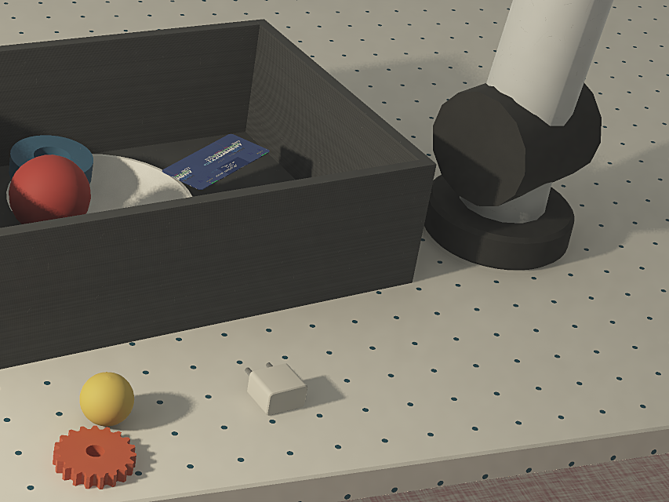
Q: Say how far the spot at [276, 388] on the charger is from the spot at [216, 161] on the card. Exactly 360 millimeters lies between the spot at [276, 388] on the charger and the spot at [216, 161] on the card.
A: Straight line: 360 millimeters.
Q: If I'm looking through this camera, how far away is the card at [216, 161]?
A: That's 1736 millimeters.
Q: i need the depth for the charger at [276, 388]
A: The depth is 1461 millimeters.
